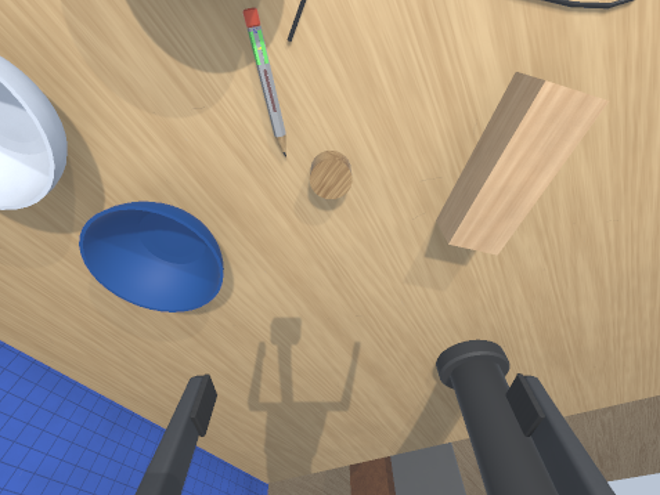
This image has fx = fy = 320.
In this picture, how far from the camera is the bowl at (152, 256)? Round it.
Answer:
Estimated at 0.32 m.
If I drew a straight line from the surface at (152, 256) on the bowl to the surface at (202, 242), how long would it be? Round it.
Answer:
approx 0.06 m
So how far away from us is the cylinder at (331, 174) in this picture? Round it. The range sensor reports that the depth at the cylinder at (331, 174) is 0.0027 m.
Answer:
About 0.25 m, going by the photo. Is 0.0027 m a typo?
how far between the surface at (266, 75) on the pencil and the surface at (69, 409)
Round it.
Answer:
approx 0.52 m
